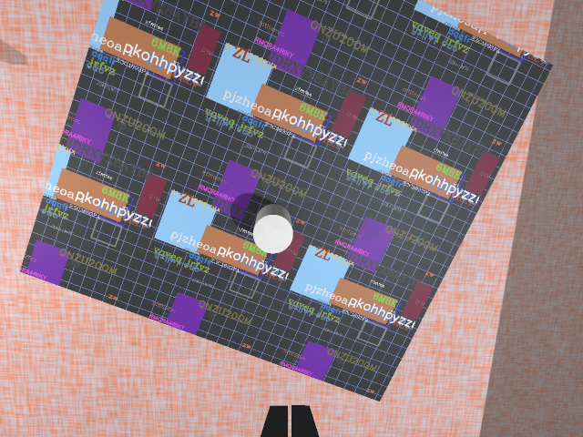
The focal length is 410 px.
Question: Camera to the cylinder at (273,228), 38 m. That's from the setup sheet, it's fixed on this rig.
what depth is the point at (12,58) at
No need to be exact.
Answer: 39 cm

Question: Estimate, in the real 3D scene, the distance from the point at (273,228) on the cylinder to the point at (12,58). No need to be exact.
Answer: 30 cm

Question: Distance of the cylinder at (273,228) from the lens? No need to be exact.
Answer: That 38 m doesn't fit this picture. I'd estimate 38 cm.

